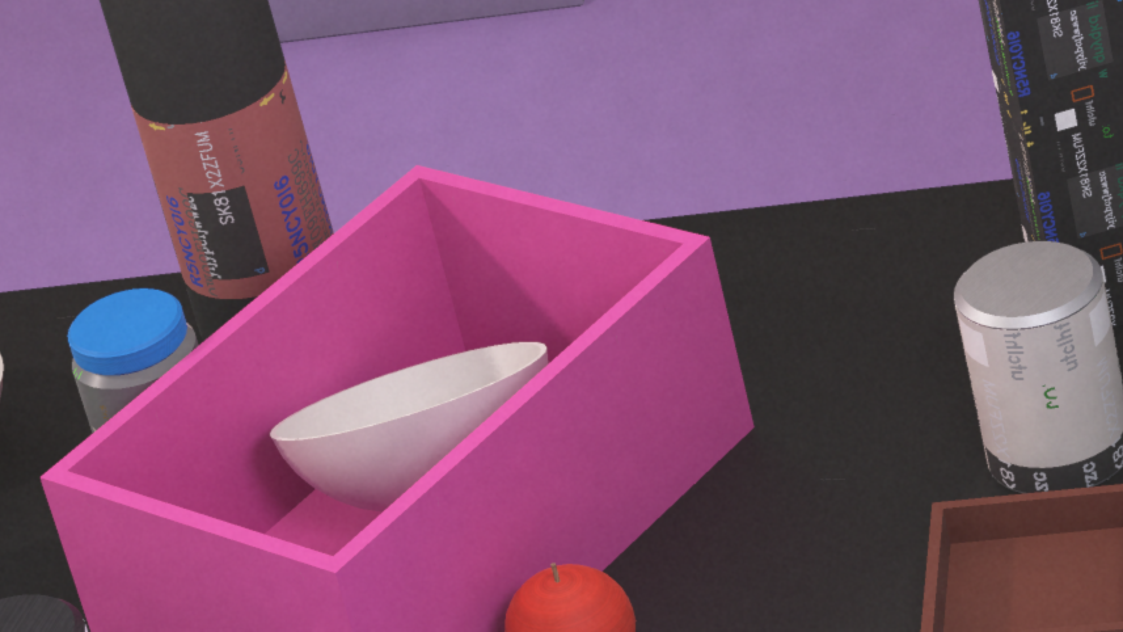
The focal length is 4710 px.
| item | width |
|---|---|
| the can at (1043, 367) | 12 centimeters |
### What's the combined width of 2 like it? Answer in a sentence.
That comes to 24 centimeters.

